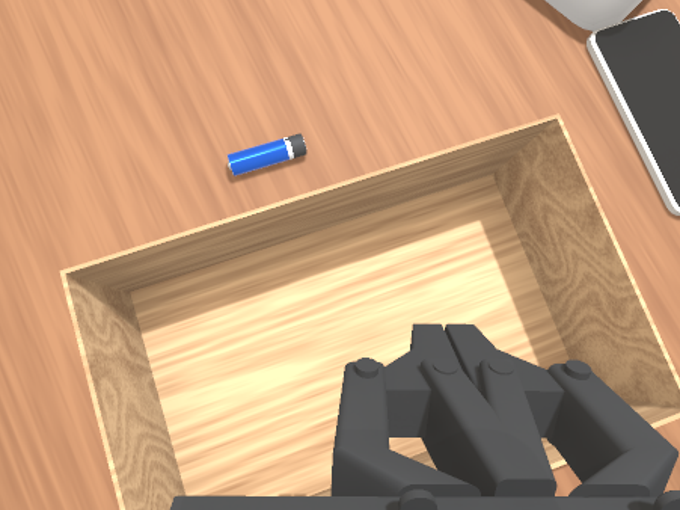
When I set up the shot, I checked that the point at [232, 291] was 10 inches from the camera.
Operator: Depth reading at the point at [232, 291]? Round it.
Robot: 10 inches.
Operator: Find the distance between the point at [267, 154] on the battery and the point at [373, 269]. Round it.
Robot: About 3 inches.
